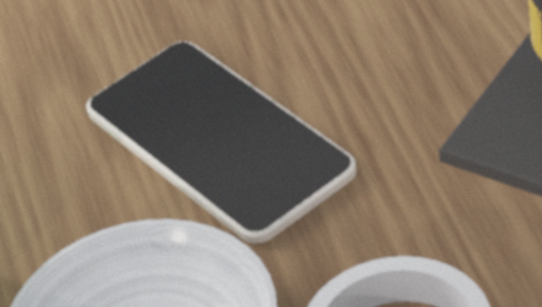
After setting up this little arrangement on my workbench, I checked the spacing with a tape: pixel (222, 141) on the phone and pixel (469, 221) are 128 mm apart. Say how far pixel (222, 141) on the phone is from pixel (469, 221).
128 mm.
